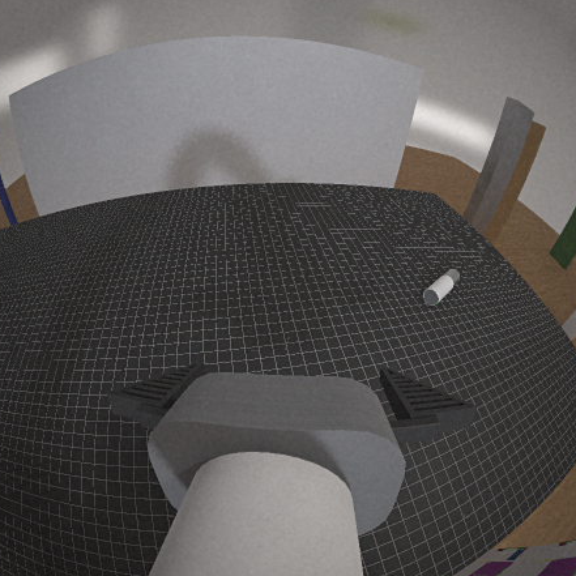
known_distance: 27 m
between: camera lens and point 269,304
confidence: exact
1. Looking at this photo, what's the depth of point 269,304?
Roughly 26.7 cm. The 27 m figure must have the wrong number or unit.
